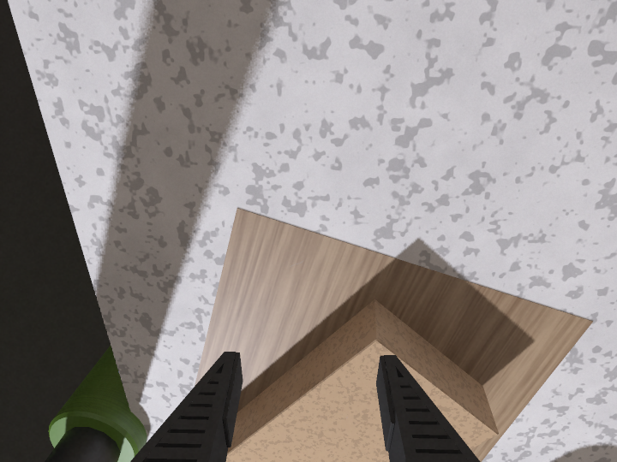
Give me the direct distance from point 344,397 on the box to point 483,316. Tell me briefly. My estimate is 11.9 cm.
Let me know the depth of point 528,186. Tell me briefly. That's 26.6 cm.
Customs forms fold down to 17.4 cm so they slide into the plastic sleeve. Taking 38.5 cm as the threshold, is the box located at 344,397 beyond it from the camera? no
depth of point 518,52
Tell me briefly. Roughly 23.4 cm from the viewpoint.
